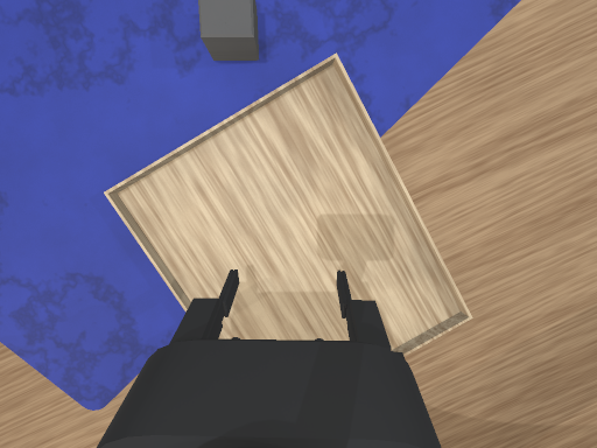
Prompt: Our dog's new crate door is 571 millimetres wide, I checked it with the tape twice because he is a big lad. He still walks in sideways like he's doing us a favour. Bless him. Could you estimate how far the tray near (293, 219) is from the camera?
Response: 212 millimetres.

